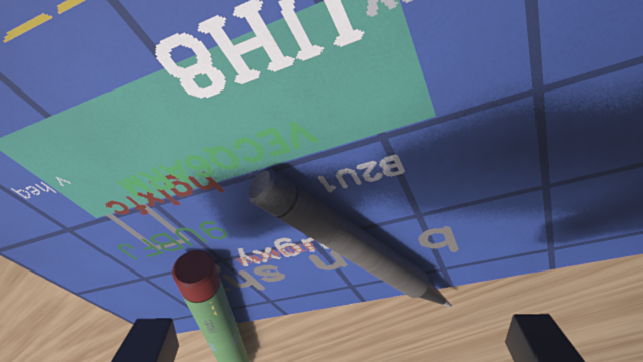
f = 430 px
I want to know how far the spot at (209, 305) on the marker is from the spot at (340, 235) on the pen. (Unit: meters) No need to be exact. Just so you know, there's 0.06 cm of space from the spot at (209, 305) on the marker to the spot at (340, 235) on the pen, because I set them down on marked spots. I think there's been a mix-up: it looks like 0.06m, not 0.06 cm.
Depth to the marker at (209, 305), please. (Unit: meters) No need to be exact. About 0.15m
